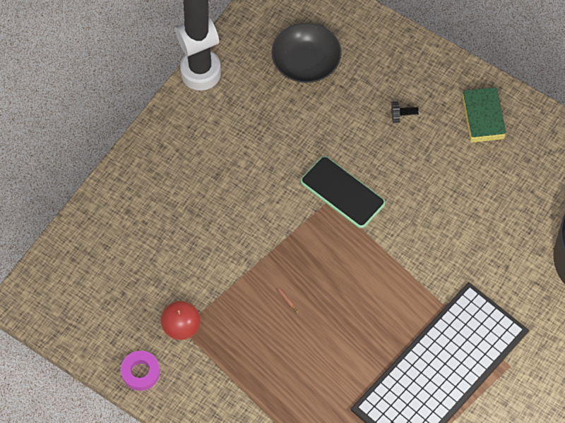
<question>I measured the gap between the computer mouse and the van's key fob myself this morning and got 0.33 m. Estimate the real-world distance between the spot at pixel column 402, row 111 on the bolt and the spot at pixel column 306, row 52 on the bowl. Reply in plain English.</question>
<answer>Straight-line distance, the spot at pixel column 402, row 111 on the bolt to the spot at pixel column 306, row 52 on the bowl: 0.22 m.</answer>
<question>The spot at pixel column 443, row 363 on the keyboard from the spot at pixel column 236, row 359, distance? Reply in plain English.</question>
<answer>The direct distance between the spot at pixel column 443, row 363 on the keyboard and the spot at pixel column 236, row 359 works out to 0.34 m.</answer>
